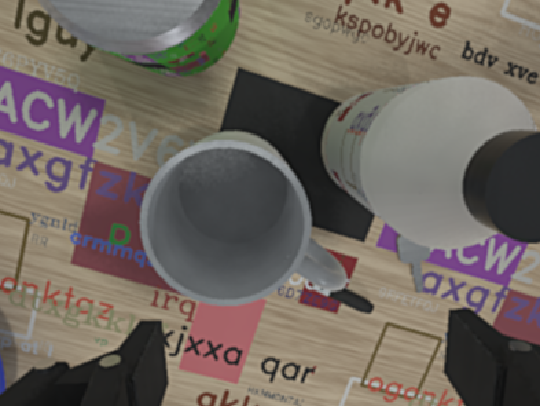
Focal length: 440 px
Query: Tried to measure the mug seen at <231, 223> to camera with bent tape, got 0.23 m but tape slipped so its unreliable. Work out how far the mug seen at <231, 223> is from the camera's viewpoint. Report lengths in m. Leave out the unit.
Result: 0.28
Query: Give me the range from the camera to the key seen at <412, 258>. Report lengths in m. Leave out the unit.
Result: 0.29
